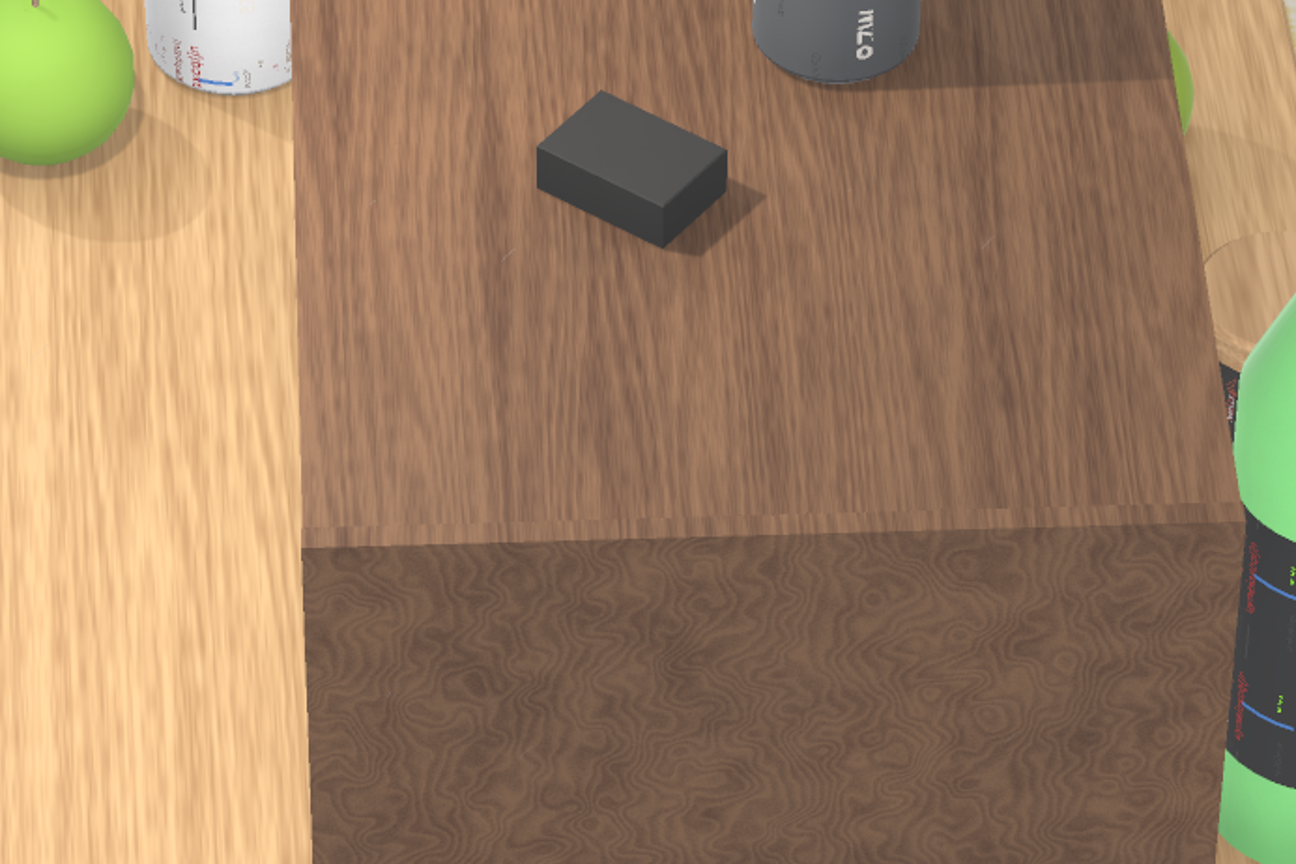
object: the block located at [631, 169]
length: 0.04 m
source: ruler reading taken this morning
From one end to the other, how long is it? 0.04 m
